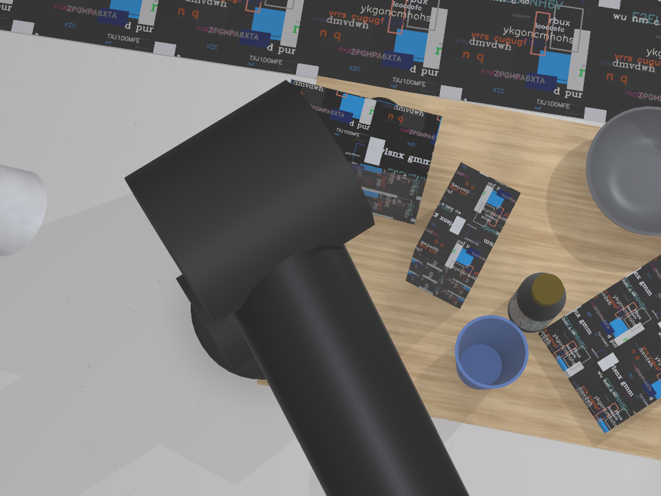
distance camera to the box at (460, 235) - 1387 mm
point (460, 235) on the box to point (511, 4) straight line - 1165 mm
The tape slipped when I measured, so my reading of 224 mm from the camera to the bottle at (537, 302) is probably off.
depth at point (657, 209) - 1553 mm
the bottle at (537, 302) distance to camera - 1415 mm
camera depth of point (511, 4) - 2469 mm
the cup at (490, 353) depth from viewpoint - 1522 mm
